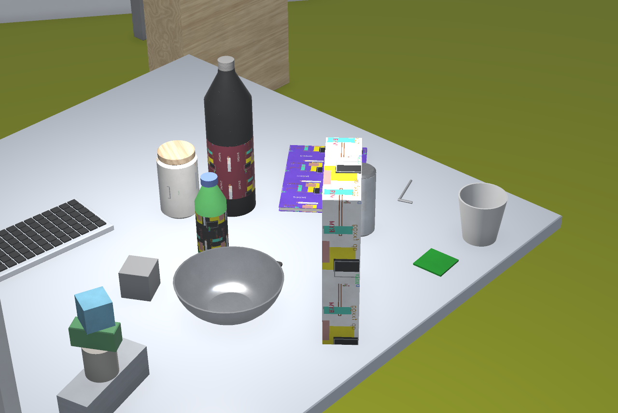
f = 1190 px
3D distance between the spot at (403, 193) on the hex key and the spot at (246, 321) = 0.5 meters
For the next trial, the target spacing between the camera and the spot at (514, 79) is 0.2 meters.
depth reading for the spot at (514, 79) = 4.3 meters
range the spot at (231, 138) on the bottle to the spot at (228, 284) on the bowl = 0.3 meters
